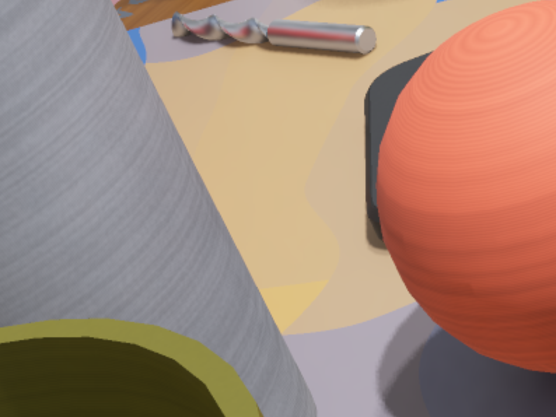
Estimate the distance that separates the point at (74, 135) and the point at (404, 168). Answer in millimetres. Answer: The distance is about 50 mm.
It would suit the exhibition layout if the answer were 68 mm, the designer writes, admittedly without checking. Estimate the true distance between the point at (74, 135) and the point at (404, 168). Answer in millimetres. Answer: Roughly 50 mm.
